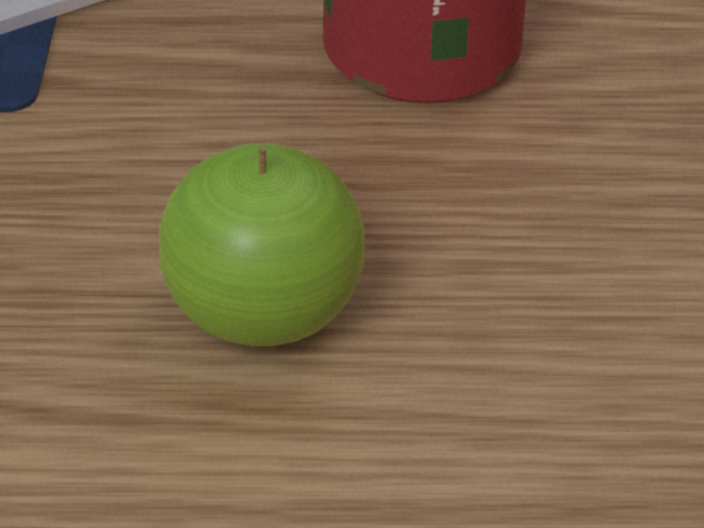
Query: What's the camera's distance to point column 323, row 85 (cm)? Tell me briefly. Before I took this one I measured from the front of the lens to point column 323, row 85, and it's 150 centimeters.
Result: That's given as 150 centimeters.
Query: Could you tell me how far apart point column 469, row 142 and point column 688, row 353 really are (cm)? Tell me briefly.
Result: Straight line: 18.5 centimeters.
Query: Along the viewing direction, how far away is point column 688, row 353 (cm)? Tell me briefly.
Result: 135.4 centimeters.
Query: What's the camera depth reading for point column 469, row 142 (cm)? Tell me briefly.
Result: The depth is 146.7 centimeters.
